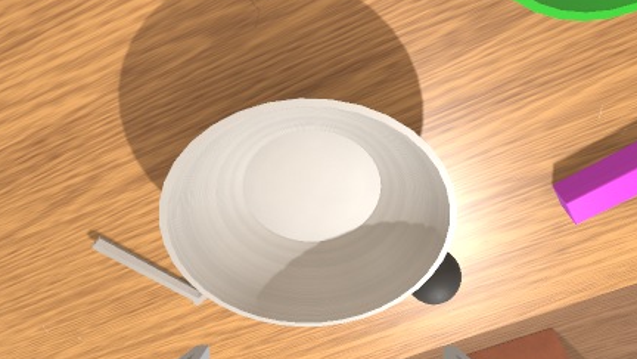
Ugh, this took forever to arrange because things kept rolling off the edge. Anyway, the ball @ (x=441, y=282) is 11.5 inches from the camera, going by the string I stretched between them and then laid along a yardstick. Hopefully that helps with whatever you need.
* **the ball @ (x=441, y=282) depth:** 11.5 inches.
